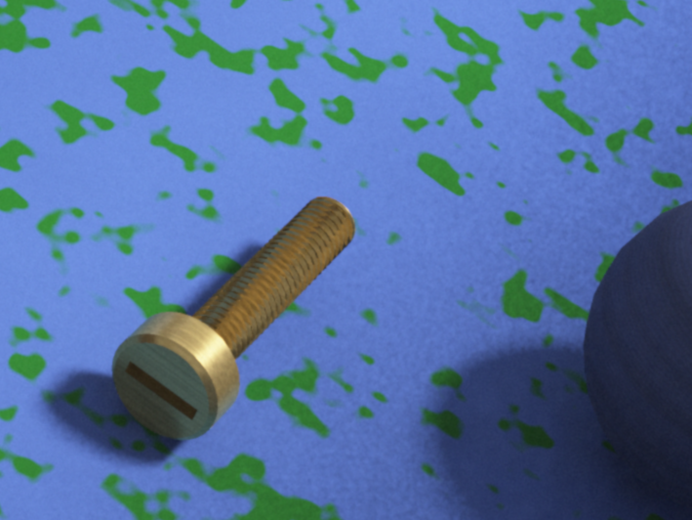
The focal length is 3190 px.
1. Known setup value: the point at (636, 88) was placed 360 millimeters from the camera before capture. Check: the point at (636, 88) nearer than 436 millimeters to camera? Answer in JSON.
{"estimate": true}
